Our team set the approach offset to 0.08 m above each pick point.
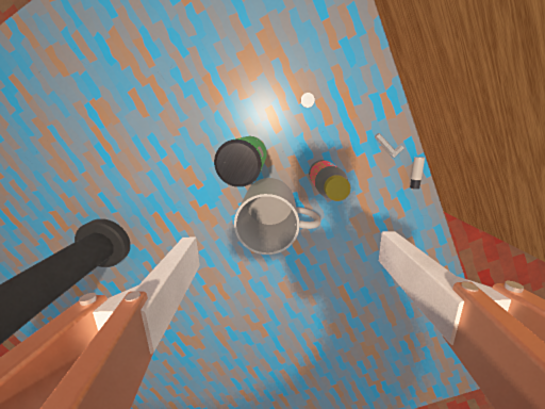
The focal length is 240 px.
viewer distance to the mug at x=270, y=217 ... 0.42 m
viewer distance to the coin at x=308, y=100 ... 0.36 m
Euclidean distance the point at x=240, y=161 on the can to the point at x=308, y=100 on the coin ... 0.17 m
